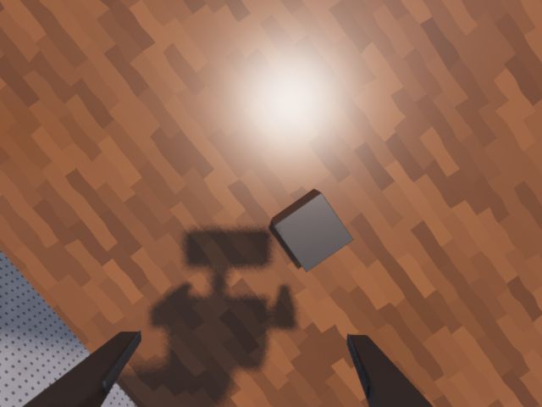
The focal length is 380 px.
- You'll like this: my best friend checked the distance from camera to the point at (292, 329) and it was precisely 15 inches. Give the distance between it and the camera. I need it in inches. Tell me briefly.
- Using the given value, 15 inches.
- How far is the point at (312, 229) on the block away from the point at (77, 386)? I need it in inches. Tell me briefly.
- 9 inches
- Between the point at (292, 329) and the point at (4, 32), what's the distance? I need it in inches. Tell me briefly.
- I get 15 inches.
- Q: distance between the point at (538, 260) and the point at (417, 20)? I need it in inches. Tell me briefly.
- 10 inches
